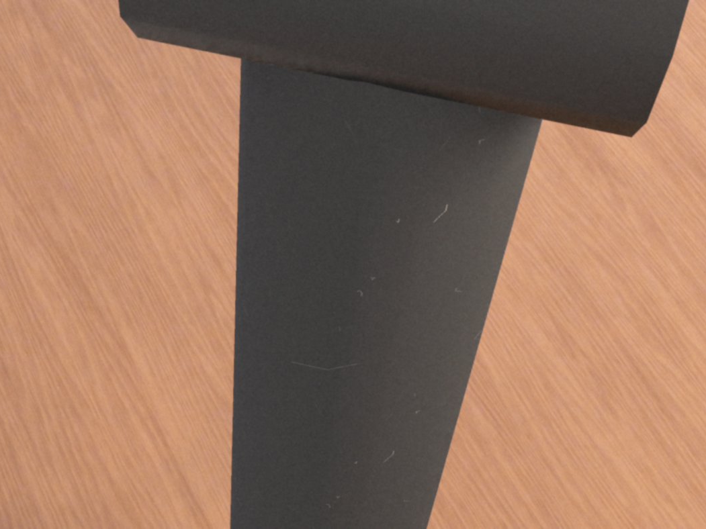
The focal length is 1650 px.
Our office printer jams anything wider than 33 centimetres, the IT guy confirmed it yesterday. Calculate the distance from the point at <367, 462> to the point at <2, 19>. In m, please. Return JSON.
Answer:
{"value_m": 0.859}
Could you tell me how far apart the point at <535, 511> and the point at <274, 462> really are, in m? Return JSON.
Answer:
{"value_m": 0.521}
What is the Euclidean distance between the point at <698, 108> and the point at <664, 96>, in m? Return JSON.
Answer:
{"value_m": 0.029}
